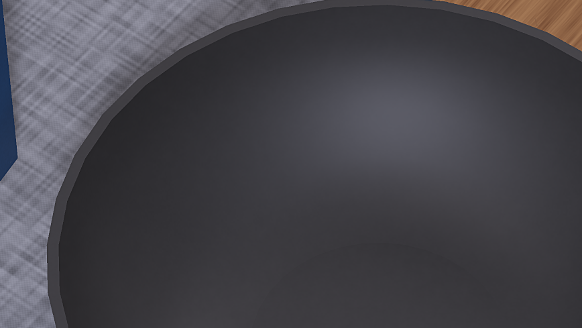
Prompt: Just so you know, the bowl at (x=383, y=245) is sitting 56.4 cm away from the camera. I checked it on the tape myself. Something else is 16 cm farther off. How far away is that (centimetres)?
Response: 72.4 cm

